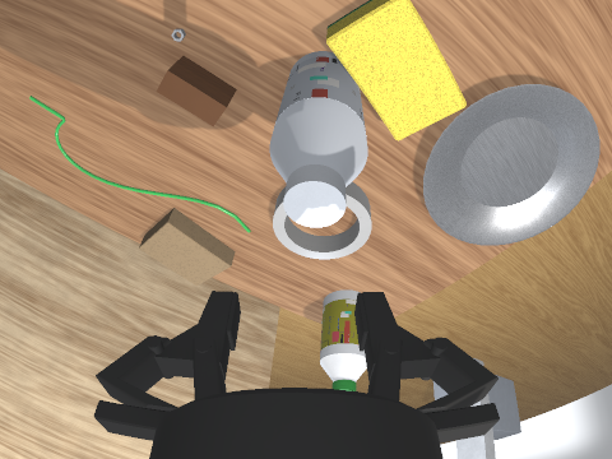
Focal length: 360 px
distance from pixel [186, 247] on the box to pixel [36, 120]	9.2 inches
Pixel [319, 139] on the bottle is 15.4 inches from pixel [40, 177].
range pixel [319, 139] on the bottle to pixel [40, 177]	15.4 inches
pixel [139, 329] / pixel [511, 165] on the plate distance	27.9 inches
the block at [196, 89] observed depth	9.7 inches
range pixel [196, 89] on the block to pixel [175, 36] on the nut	2.1 inches
